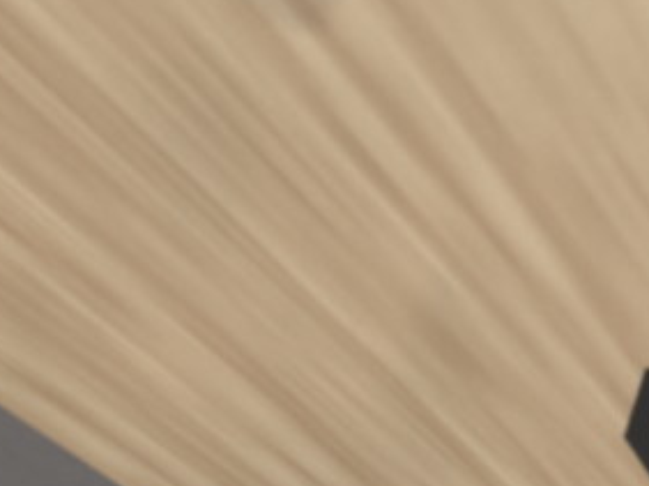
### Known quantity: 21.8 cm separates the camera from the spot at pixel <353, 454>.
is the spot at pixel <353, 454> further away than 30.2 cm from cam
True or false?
False

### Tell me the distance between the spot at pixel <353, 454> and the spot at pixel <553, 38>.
14.8 cm

